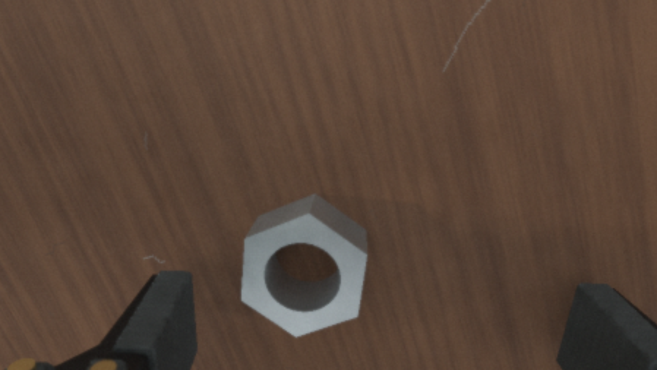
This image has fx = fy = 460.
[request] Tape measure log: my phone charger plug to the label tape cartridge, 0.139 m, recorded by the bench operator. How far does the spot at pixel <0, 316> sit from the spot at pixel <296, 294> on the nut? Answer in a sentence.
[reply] Between the spot at pixel <296, 294> on the nut and the spot at pixel <0, 316>, the distance is 0.104 m.
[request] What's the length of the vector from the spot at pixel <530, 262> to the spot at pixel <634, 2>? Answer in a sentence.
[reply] In the real scene, the spot at pixel <530, 262> and the spot at pixel <634, 2> are separated by 0.071 m, point to point.
